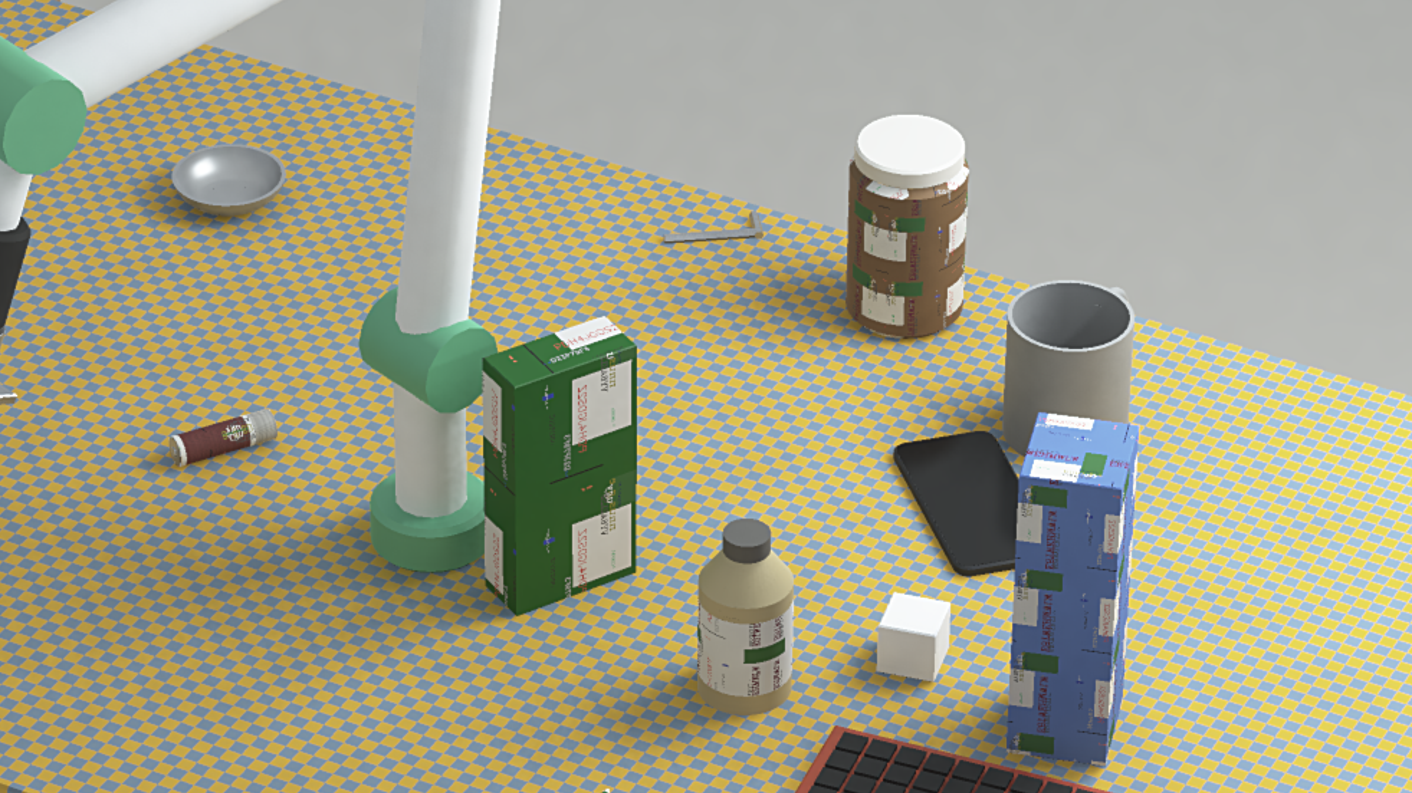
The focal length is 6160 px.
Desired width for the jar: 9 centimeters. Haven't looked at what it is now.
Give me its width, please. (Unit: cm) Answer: Something like 8 centimeters.
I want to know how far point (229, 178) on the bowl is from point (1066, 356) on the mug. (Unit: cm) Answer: They're about 67 centimeters apart.
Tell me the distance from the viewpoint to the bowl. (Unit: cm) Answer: Looks like 435 centimeters.
